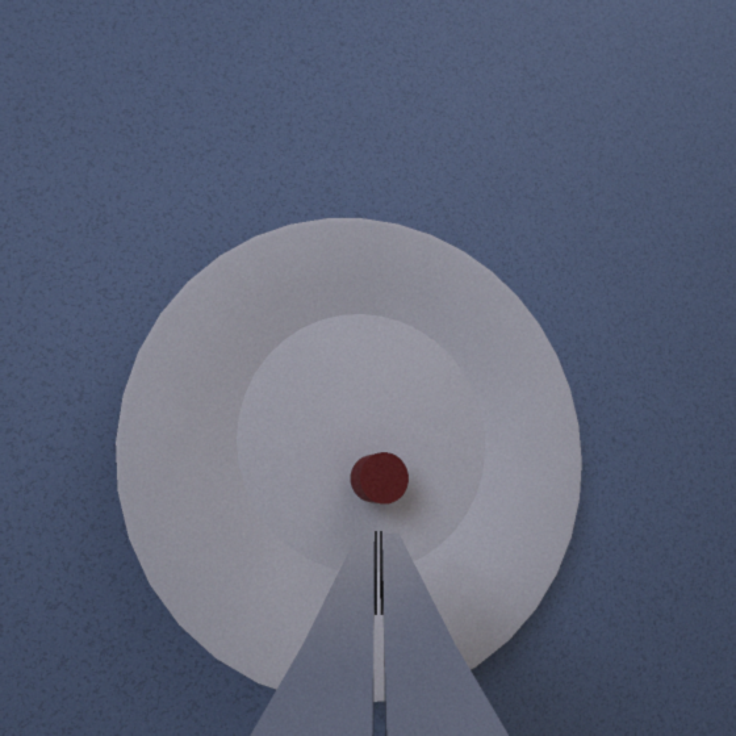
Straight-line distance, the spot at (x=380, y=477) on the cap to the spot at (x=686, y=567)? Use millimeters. 212
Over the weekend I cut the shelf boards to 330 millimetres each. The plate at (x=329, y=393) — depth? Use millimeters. 253
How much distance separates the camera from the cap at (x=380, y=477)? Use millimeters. 227
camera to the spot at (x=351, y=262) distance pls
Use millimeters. 265
